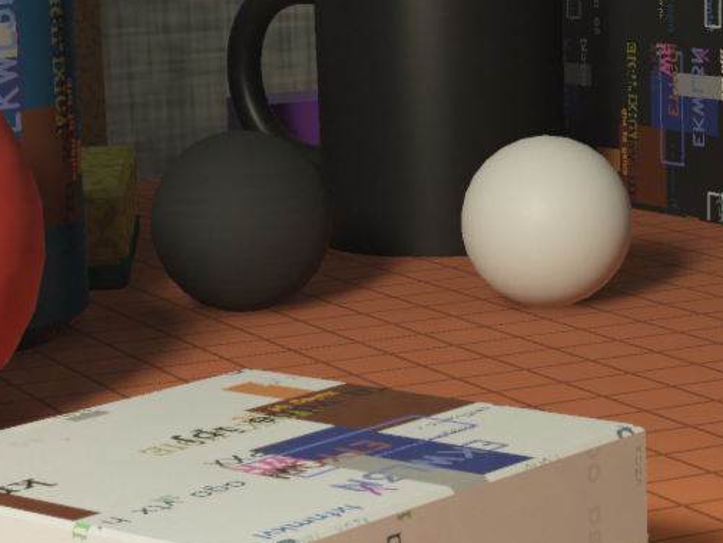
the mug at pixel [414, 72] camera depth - 0.66 meters
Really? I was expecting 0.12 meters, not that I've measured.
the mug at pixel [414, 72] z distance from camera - 0.66 meters
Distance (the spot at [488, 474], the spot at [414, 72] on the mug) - 0.34 meters
